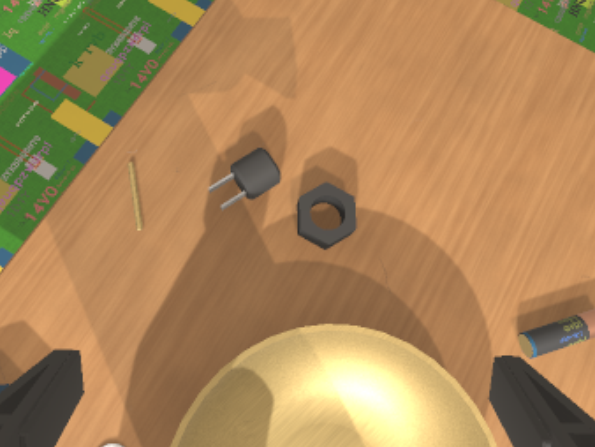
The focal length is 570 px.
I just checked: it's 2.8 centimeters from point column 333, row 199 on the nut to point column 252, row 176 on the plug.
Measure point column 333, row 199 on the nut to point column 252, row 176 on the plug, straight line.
2.8 centimeters
